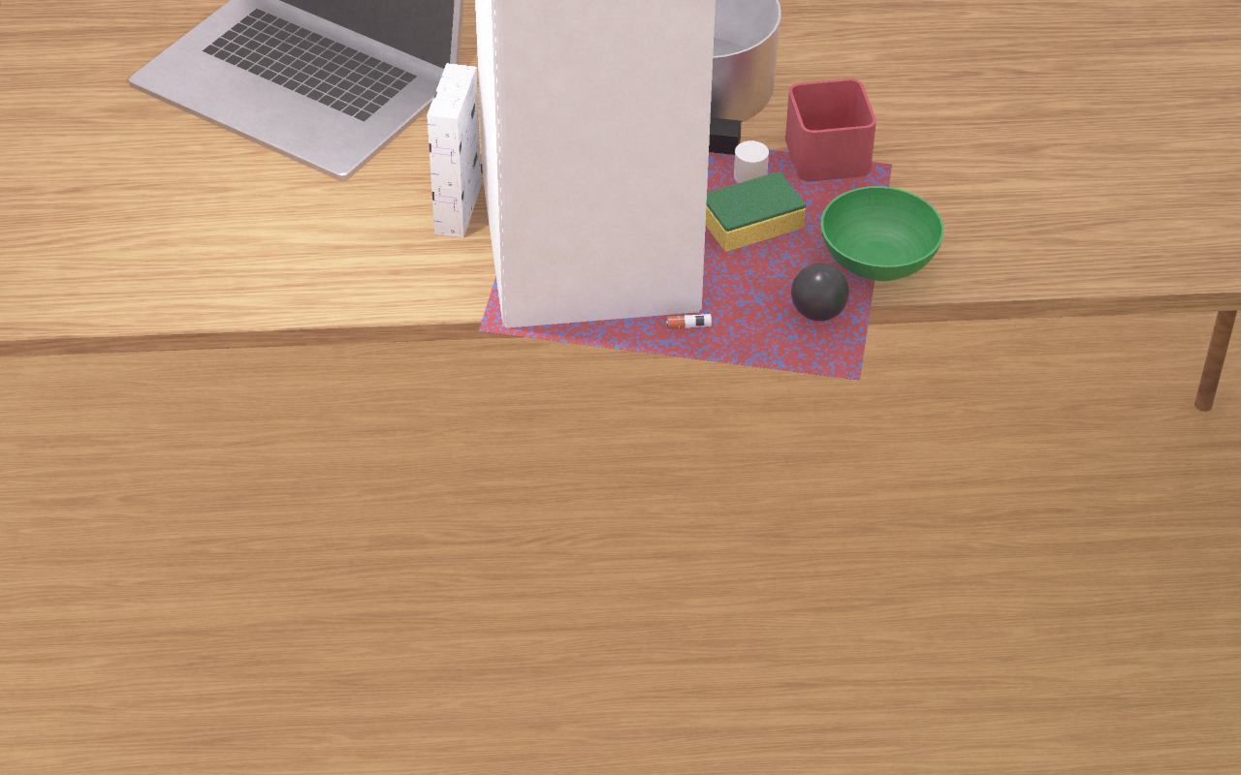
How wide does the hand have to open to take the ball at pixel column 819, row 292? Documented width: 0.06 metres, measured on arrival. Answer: 0.06 metres
